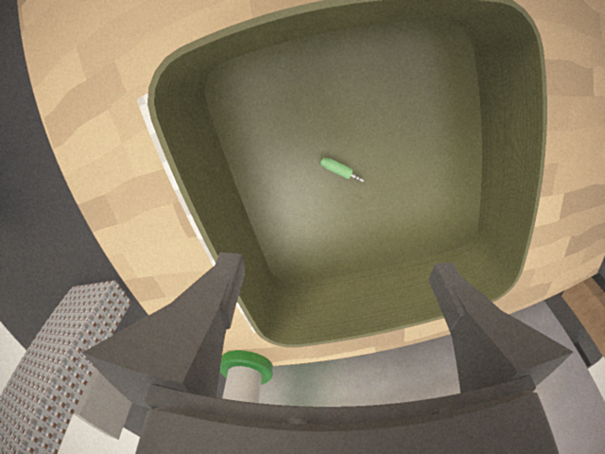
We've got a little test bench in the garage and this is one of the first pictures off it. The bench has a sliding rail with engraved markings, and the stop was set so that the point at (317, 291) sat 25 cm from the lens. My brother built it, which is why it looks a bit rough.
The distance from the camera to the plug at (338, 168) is 19.7 cm.
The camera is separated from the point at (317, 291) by 25 cm.
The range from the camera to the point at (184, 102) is 14.5 cm.
